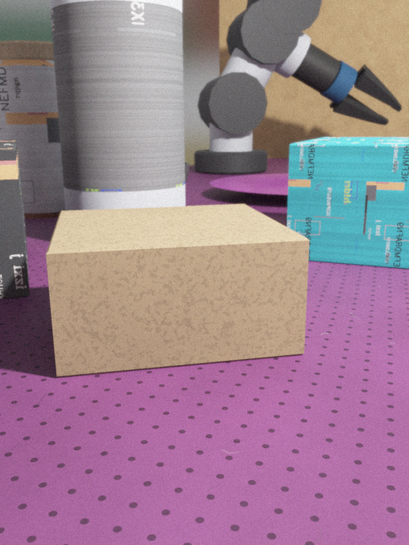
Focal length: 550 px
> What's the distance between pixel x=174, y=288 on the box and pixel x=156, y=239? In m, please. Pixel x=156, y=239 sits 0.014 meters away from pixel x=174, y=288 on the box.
0.014 meters
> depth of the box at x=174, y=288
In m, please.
About 0.137 meters
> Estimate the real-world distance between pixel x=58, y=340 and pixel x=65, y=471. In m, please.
About 0.041 meters
